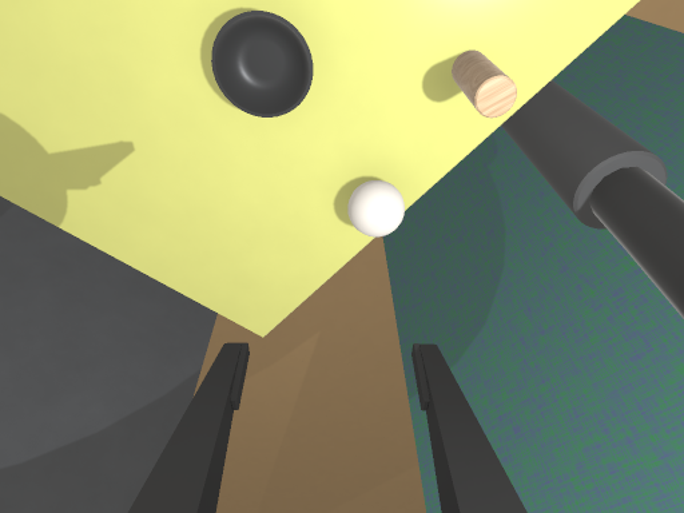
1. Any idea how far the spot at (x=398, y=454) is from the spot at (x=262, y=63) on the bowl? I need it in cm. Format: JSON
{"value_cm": 248.6}
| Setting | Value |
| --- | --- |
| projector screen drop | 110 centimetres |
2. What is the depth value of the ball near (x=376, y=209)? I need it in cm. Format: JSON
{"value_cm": 41.3}
